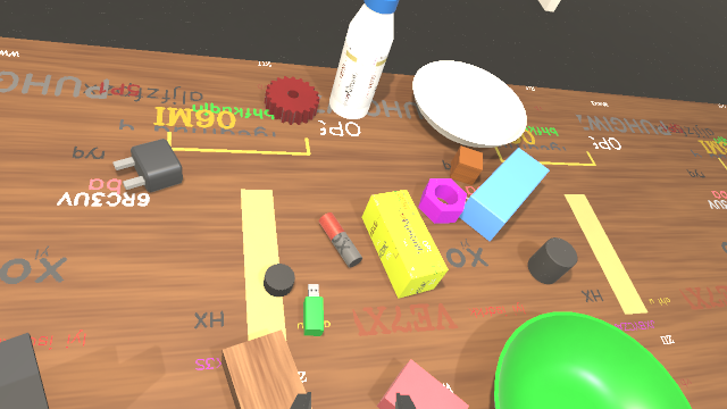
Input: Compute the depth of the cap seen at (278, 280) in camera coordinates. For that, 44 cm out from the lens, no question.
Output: 44 cm.
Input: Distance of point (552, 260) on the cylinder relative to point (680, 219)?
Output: 28 cm.
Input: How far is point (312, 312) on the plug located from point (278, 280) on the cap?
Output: 4 cm.
